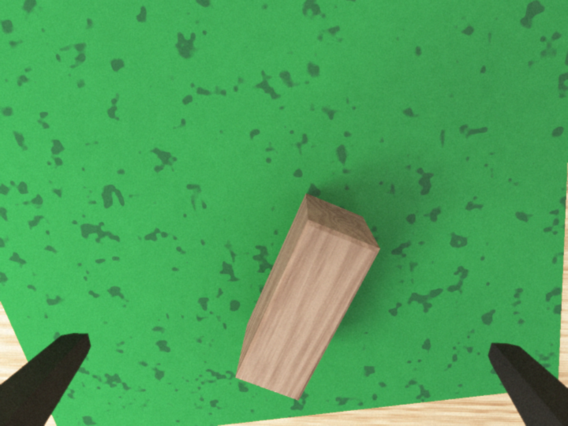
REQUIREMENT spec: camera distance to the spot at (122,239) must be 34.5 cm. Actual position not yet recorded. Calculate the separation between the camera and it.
17.5 cm

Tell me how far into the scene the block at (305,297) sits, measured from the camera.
13.7 cm

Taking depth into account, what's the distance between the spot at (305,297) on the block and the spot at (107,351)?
12.3 cm

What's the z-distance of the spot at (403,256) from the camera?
17.3 cm

